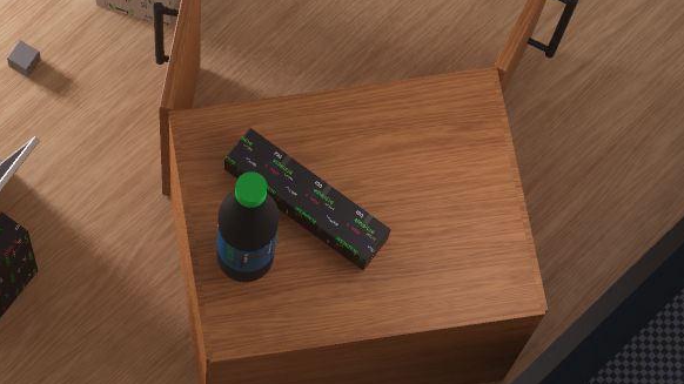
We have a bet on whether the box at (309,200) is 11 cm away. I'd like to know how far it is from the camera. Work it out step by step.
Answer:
Physical span ≈ 5.0 cm
Opposite edges: (292, 217), (320, 178)
Span in the image = sqrt((320 - 292)^2 + (217 - 178)^2) = 48 px
Focal length ≈ 2100 px
Distance = focal length * physical span / span in the image = 2100 * 5.0 / 48 = 218.8 cm
